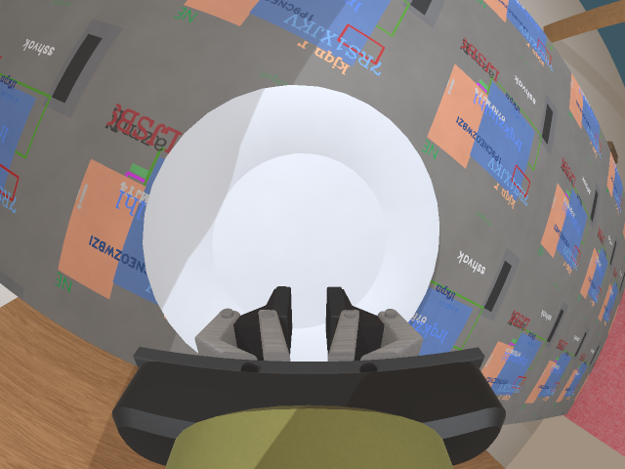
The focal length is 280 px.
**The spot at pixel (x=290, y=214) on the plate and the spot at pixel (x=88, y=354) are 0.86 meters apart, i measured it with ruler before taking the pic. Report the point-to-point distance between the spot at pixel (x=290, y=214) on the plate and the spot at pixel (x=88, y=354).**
0.86 meters

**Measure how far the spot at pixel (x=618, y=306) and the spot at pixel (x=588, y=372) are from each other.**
approximately 0.336 meters

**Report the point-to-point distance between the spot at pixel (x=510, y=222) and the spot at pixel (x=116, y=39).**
approximately 0.61 meters

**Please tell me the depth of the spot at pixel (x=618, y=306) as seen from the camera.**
approximately 0.722 meters

